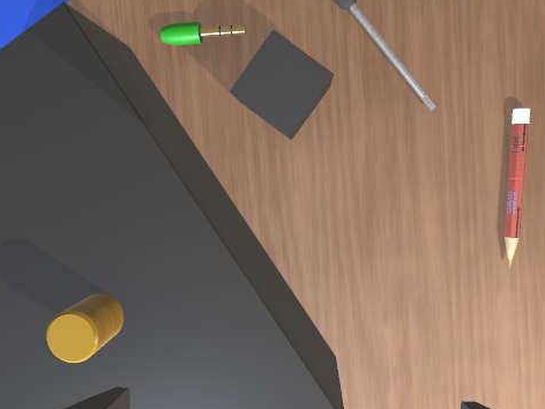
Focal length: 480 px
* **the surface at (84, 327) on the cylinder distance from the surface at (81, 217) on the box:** 0.058m.
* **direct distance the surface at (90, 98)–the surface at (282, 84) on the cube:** 0.103m.
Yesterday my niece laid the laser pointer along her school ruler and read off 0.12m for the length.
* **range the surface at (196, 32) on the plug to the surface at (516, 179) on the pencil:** 0.222m.
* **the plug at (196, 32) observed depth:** 0.307m.
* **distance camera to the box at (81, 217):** 0.242m.
